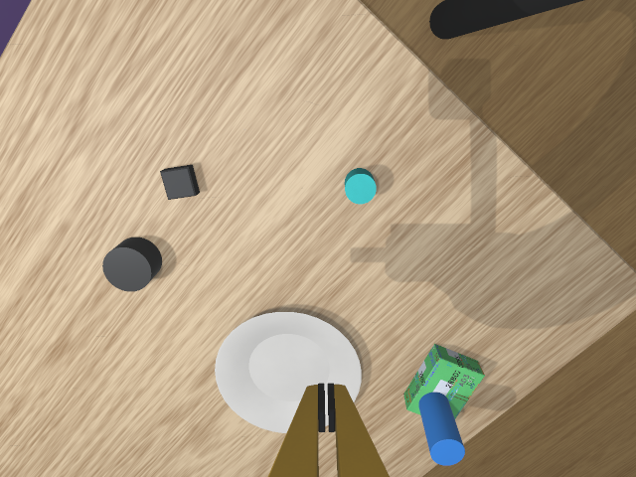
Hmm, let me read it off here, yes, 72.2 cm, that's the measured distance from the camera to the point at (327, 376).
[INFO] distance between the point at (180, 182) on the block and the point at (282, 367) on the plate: 33.1 cm
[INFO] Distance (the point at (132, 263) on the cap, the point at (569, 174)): 162.8 cm
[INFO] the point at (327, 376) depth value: 72.2 cm
